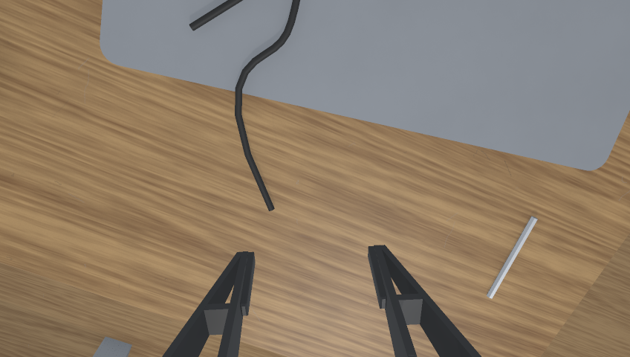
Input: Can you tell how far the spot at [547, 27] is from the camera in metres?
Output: approximately 0.303 m
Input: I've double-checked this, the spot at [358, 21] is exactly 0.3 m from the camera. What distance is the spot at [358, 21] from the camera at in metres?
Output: 0.3 m
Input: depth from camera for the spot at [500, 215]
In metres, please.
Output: approximately 0.353 m
